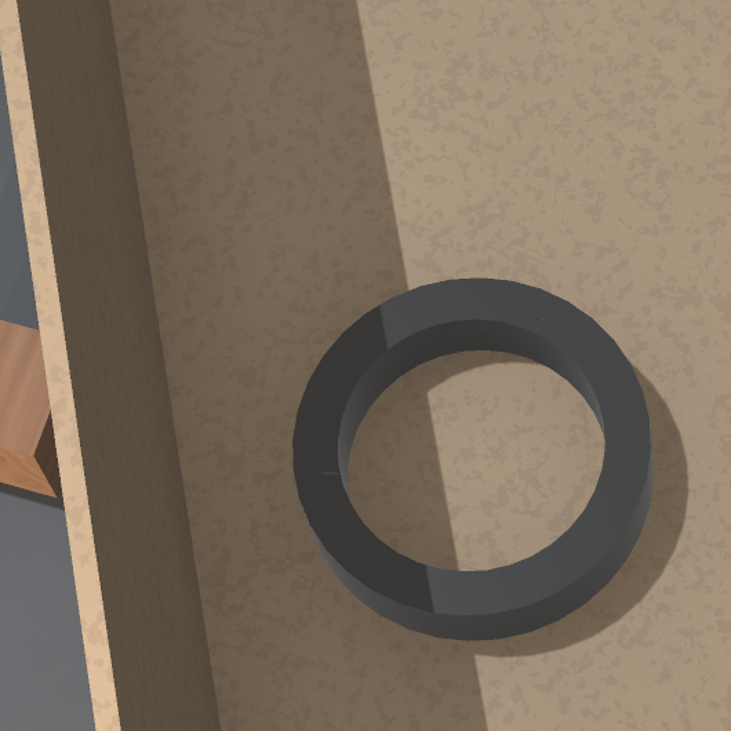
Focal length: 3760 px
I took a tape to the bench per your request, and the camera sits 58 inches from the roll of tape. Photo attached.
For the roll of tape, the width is 5 inches.
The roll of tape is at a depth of 58 inches.
